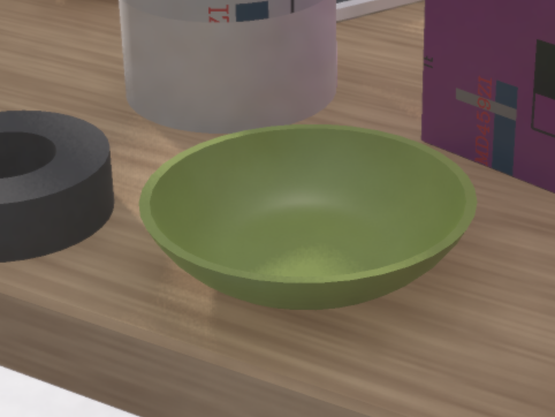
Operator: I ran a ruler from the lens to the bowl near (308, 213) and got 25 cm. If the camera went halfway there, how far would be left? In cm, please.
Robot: 12.5
